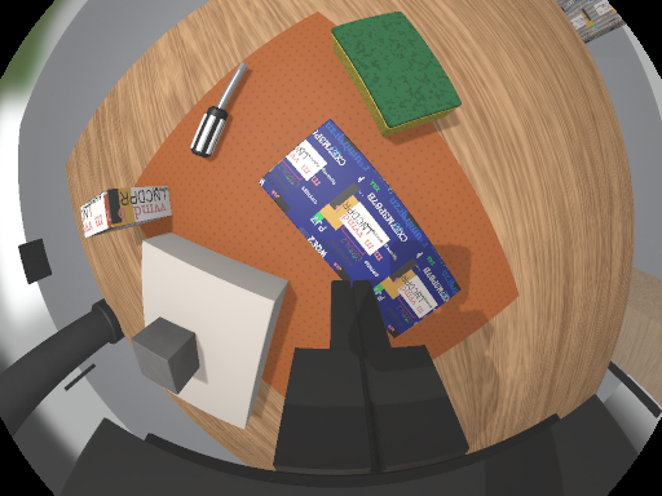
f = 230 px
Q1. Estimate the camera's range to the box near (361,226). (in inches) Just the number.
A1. 7.1

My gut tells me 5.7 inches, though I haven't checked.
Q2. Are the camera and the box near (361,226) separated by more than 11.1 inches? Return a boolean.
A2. false

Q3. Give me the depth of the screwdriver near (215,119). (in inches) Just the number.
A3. 7.1

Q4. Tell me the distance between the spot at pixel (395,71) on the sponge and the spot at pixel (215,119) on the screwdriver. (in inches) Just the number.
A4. 6.7

